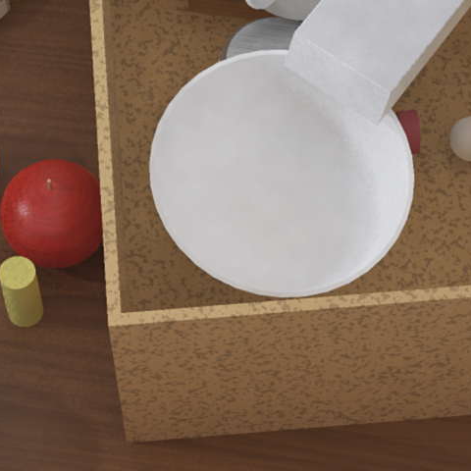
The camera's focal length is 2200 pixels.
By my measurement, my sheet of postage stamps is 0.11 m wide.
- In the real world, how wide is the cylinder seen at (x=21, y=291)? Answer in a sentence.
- It's about 0.02 m across.
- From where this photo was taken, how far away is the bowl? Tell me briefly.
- Estimated at 1.4 m.
